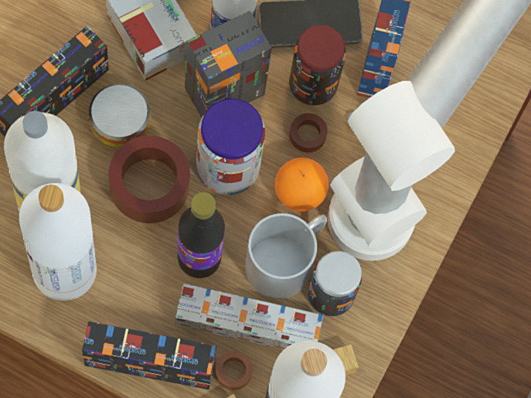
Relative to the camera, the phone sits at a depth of 2.5 m.
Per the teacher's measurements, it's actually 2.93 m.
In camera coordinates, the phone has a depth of 2.93 m.
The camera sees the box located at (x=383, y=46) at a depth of 2.72 m.
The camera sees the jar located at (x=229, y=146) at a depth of 2.68 m.
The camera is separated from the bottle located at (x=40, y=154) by 2.53 m.
